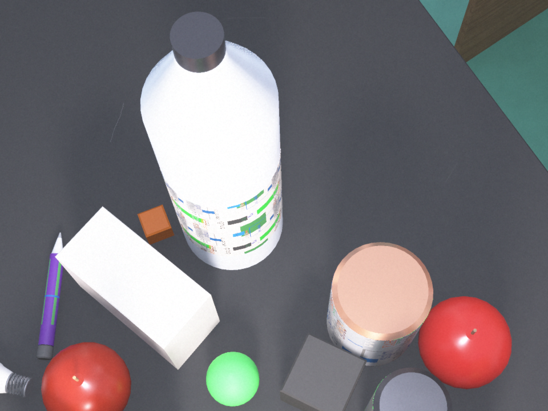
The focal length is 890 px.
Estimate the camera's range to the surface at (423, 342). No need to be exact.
Around 70 centimeters

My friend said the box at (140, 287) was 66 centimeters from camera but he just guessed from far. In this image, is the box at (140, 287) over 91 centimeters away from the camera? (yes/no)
No

